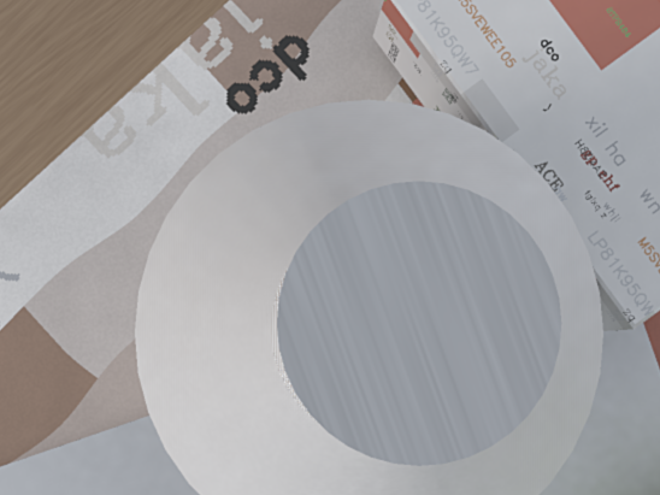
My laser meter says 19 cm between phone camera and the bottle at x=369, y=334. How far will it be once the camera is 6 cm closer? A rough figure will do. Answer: 13 cm
